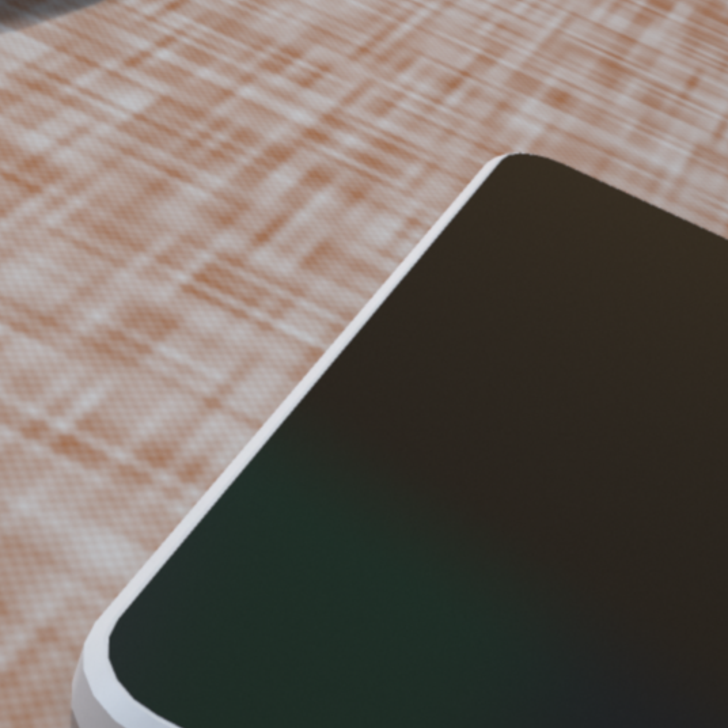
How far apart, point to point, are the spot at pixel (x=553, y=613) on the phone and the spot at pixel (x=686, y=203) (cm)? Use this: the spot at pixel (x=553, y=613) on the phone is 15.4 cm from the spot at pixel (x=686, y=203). 15.4 cm
